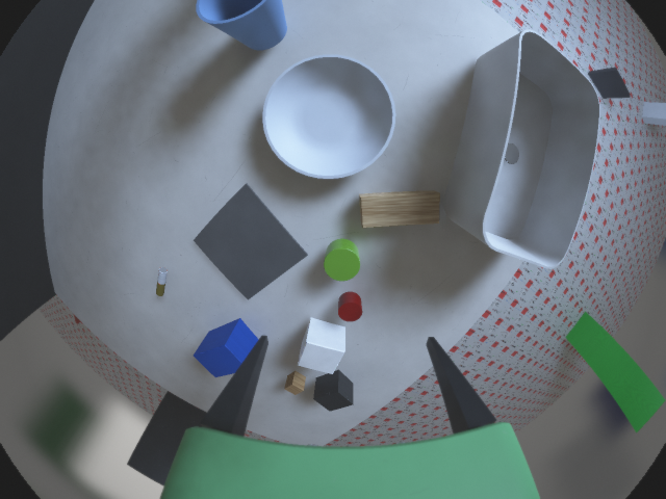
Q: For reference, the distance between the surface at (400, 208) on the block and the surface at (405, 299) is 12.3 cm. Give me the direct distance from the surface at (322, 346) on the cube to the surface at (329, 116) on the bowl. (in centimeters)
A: 24.8 cm
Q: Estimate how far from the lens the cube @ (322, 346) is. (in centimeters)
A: 26.1 cm
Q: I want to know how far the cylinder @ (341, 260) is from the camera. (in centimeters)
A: 23.9 cm
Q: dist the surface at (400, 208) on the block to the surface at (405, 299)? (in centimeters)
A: 12.3 cm
